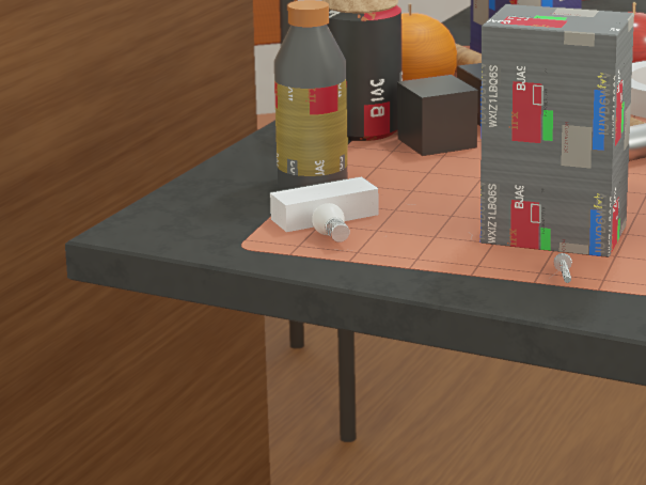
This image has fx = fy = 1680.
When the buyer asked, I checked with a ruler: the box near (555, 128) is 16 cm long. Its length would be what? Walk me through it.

Physical size ≈ 16.0 cm (from the question)
There's nothing to calculate: the length is 16.0 cm.
